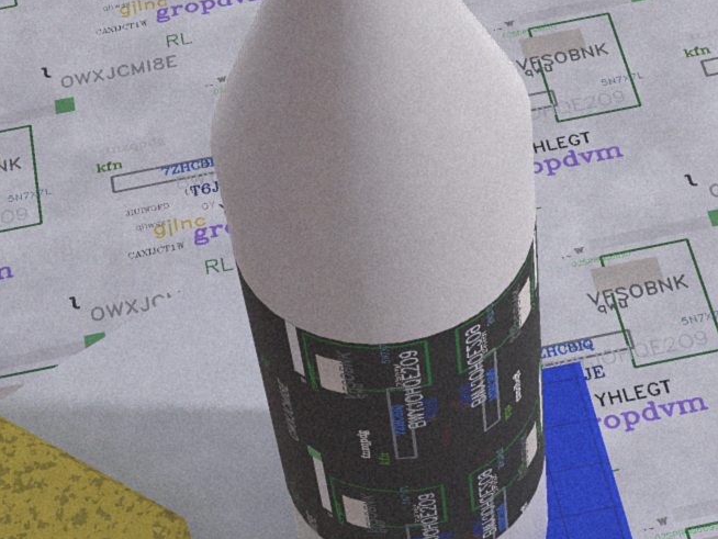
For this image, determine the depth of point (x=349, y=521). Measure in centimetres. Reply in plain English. The scene depth at point (x=349, y=521) is 58.6 centimetres.
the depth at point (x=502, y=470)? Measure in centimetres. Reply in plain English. The z-distance from the camera to point (x=502, y=470) is 57.6 centimetres.
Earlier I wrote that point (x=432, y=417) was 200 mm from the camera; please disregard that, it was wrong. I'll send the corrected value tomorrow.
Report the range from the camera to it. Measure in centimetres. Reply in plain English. The depth of point (x=432, y=417) is 53.8 centimetres.
